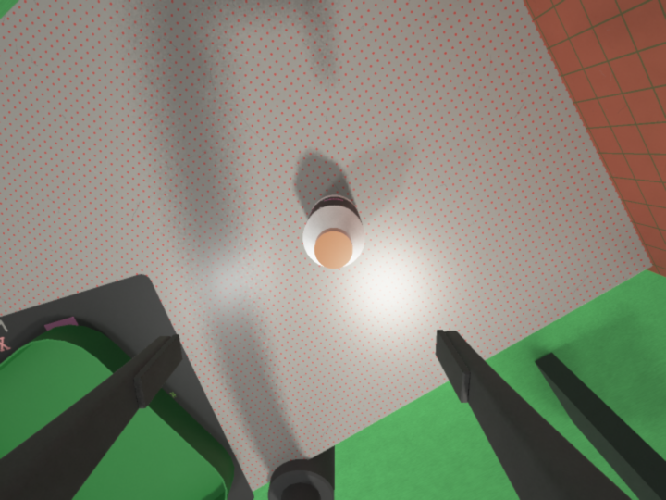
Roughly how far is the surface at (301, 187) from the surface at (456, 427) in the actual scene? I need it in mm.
roughly 1413 millimetres
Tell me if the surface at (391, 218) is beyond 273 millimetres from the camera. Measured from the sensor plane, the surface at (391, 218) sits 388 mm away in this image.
yes
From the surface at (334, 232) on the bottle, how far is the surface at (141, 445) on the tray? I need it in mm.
roughly 428 millimetres
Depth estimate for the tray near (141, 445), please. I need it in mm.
roughly 473 millimetres
